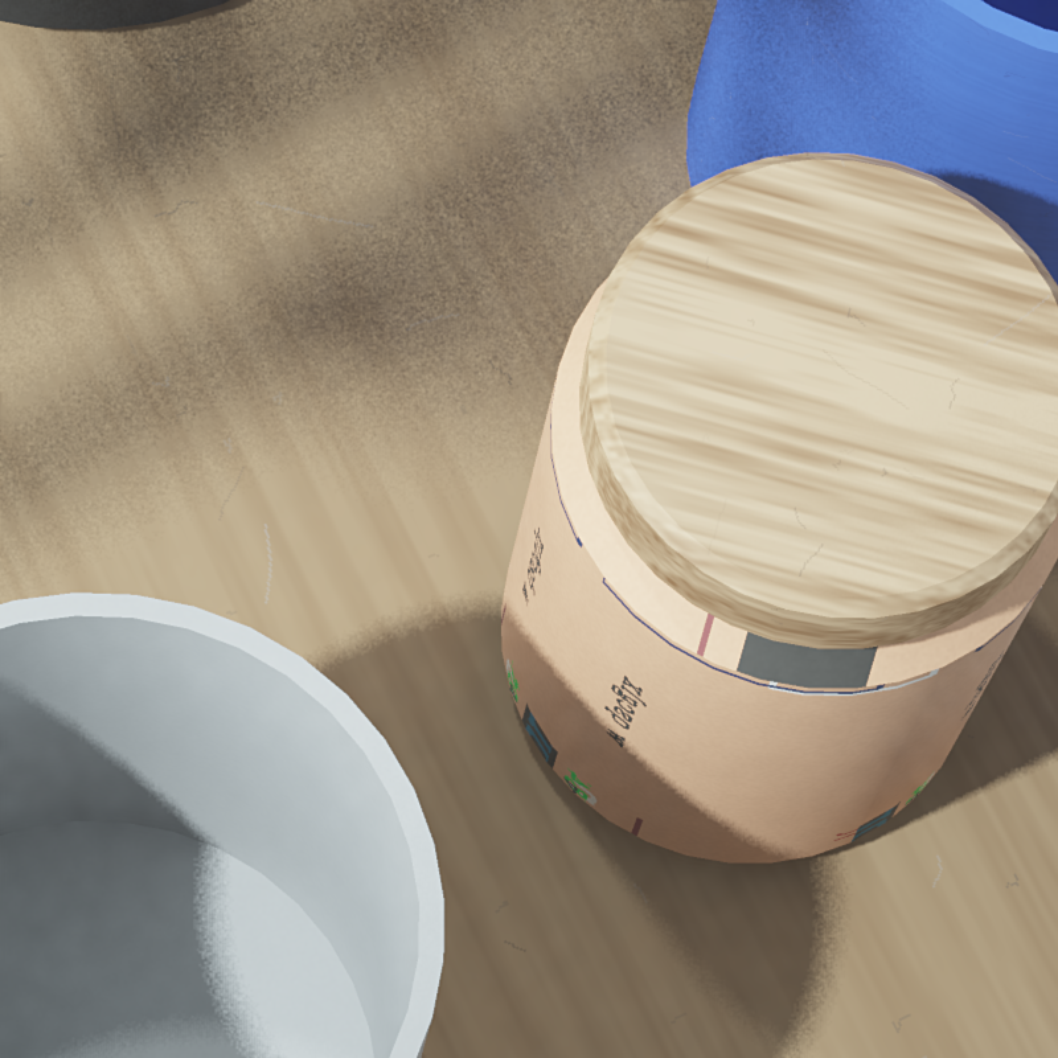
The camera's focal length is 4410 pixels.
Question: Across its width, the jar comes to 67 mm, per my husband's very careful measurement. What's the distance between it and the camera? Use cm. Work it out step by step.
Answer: Real size ≈ 6.7 cm (as stated)
Opposite edges: (555, 379), (1014, 632)
Size in the image = √((1014 - 555)² + (632 - 379)²) = 524 px
Depth = focal length · real size / size in the image = 4410 · 6.7 / 524 = 56.4 cm
